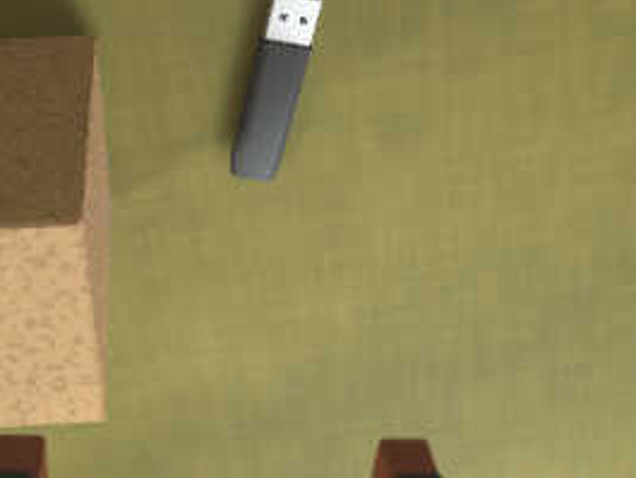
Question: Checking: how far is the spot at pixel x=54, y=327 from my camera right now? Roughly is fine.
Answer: 0.17 m

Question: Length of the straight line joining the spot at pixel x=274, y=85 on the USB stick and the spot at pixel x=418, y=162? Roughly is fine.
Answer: 0.05 m

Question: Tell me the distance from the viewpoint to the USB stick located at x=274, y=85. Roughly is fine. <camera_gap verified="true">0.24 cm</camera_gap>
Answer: It looks closer to 0.24 m, so I'd double-check that 0.24 cm.

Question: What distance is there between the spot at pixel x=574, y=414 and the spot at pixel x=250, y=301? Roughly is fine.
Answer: 0.13 m

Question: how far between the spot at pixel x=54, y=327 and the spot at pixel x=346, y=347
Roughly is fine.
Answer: 0.15 m

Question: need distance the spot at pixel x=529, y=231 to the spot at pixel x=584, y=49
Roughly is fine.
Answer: 0.06 m

